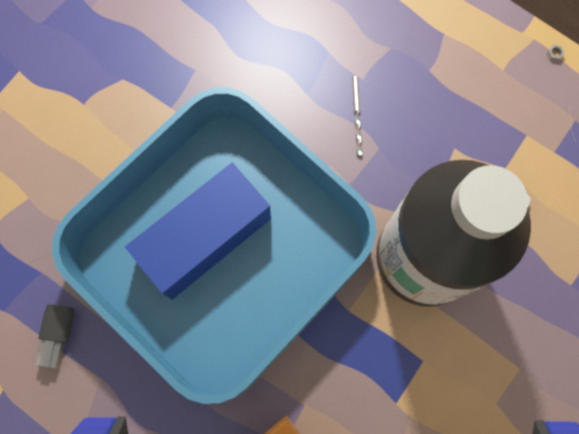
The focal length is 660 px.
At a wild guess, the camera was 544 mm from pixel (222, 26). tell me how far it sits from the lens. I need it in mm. 453
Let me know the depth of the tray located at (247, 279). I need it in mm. 409
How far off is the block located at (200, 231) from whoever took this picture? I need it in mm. 381
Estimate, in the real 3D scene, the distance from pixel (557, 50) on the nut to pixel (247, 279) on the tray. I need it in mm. 264
